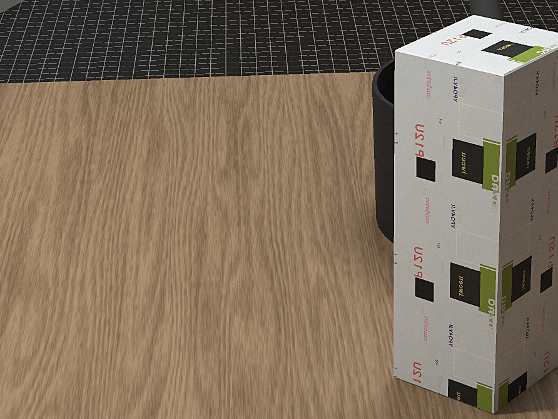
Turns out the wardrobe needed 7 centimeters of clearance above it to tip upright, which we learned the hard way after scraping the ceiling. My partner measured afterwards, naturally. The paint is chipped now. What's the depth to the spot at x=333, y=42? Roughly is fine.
About 410 centimeters.

